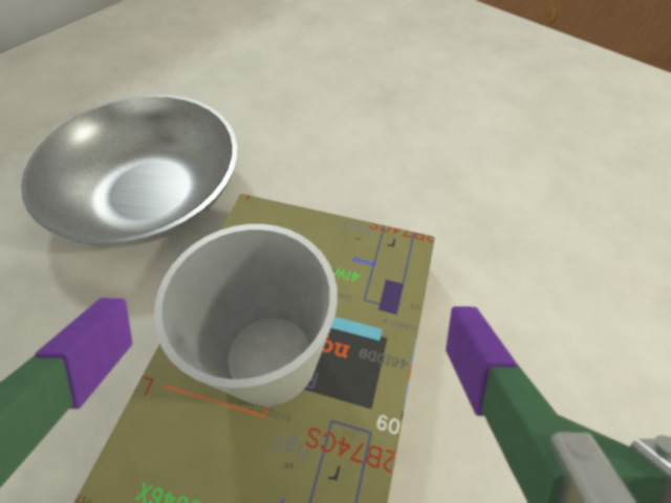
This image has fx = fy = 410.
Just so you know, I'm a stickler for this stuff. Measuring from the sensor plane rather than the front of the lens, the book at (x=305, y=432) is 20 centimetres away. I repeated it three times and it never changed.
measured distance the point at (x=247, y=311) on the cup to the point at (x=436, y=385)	12 centimetres.
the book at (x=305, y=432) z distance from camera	20 centimetres.
